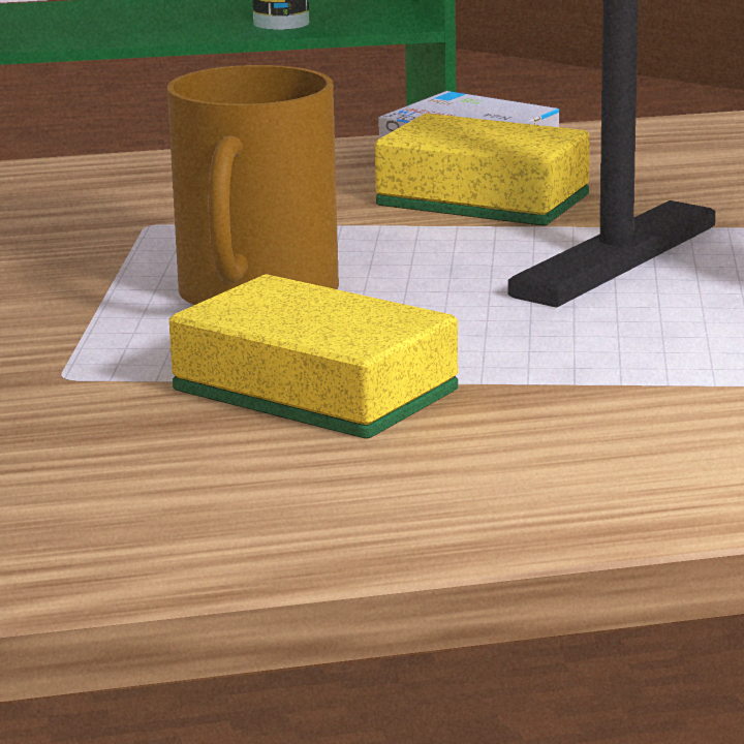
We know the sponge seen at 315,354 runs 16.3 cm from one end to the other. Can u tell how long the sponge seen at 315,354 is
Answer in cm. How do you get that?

Actual size ≈ 16.3 cm (your figure)
Answer: 16.3 cm
